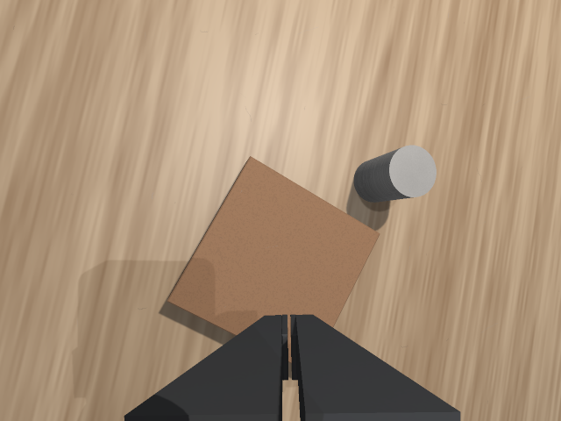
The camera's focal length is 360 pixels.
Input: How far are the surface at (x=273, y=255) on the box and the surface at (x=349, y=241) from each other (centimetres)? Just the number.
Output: 5.4
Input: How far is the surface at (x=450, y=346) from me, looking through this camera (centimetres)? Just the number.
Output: 28.8
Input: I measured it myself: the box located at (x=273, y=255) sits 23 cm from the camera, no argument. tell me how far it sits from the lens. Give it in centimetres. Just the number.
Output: 23
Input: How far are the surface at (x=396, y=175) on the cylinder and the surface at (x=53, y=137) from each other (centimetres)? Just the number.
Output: 21.9
